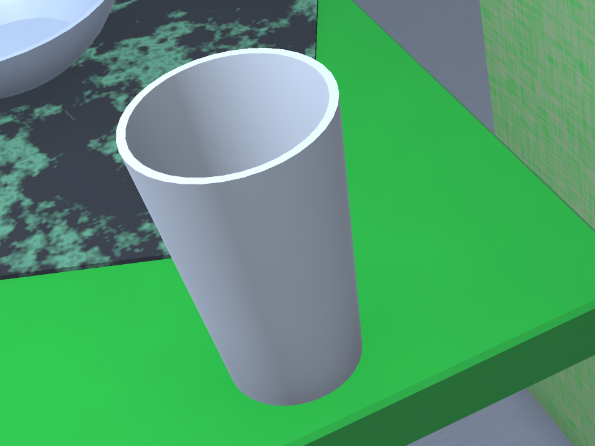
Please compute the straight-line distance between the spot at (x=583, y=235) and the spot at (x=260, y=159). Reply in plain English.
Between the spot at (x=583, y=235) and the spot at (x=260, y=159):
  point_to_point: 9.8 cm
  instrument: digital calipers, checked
The spot at (x=583, y=235) and the spot at (x=260, y=159) are 9.8 cm apart.

